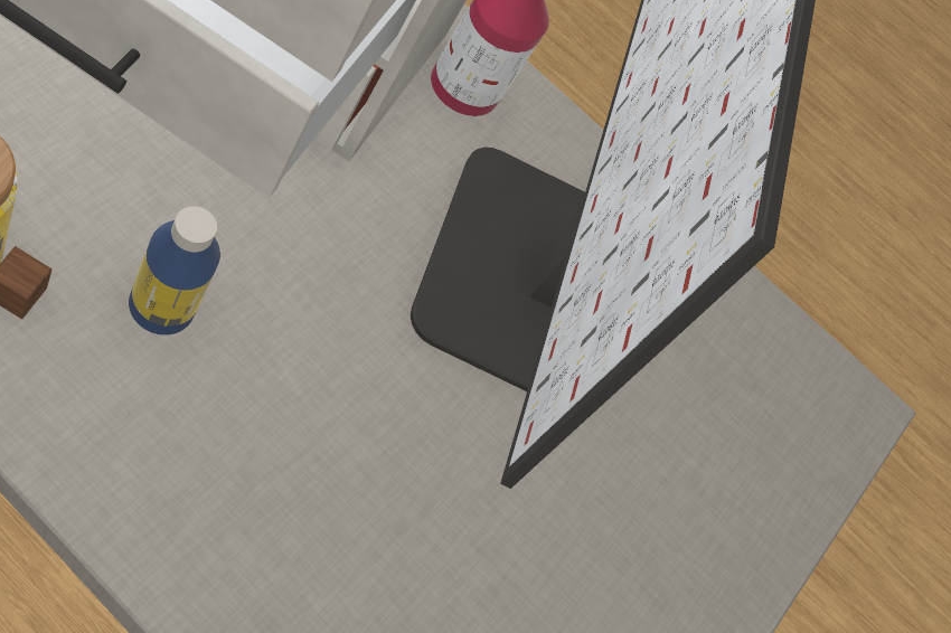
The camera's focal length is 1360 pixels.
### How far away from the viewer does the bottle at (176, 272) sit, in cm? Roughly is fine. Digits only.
96

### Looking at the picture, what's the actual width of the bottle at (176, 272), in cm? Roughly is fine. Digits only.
5

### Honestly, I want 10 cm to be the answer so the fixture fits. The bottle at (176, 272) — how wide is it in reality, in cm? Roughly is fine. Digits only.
5

